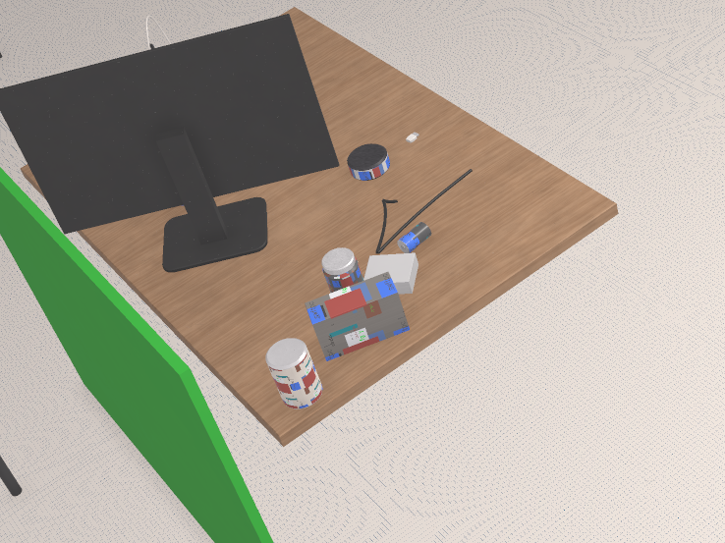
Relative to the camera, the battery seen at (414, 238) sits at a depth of 2.7 metres.
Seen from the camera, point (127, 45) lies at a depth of 4.9 metres.
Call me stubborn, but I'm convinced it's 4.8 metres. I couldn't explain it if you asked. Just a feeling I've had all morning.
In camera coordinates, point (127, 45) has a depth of 4.9 metres.
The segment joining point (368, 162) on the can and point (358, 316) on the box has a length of 0.49 metres.
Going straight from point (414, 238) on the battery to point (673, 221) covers 1.11 metres.
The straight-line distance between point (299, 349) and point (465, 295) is 0.35 metres.
